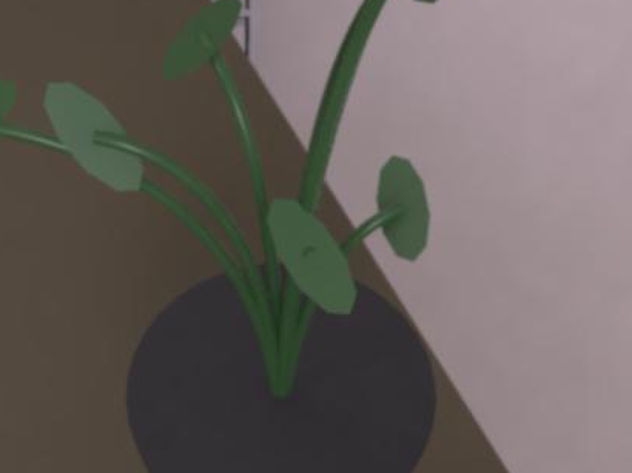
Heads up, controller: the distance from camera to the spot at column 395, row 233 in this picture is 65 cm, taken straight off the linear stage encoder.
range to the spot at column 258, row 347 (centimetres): 72.9
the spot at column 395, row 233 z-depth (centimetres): 65
